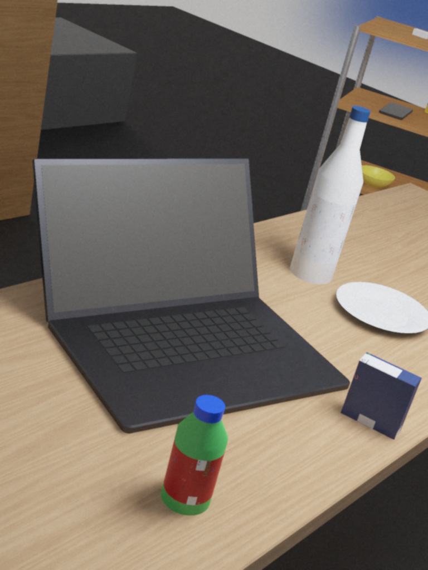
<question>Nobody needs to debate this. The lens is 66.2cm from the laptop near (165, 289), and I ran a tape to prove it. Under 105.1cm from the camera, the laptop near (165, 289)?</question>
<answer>Yep</answer>
